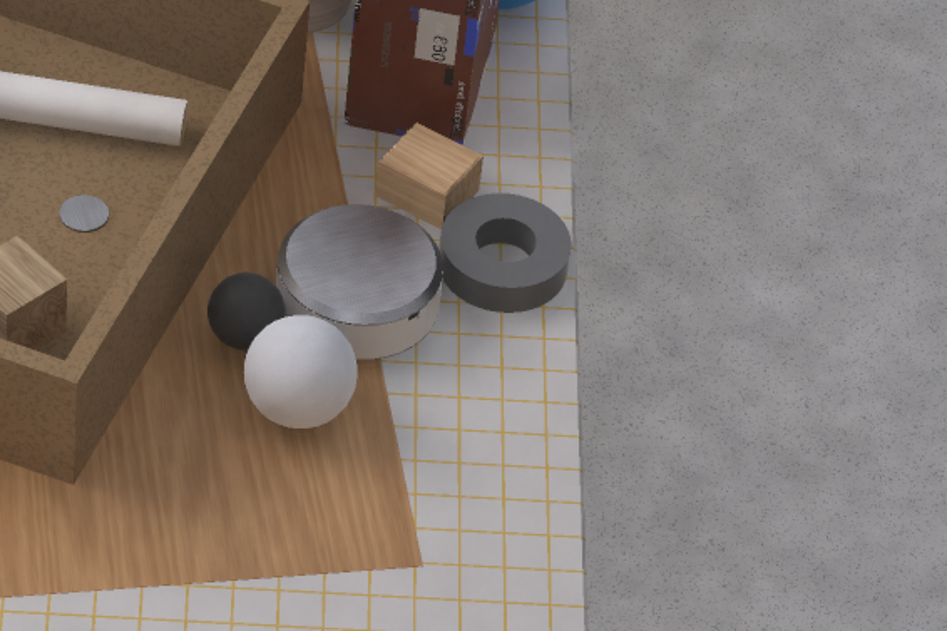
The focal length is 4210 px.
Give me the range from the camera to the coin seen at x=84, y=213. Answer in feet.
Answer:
7.2 feet
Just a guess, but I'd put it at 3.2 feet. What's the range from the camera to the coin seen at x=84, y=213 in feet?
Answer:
7.2 feet
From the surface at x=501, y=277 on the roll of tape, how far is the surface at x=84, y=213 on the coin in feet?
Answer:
0.7 feet
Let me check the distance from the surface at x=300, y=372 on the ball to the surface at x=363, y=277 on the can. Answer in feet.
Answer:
0.3 feet
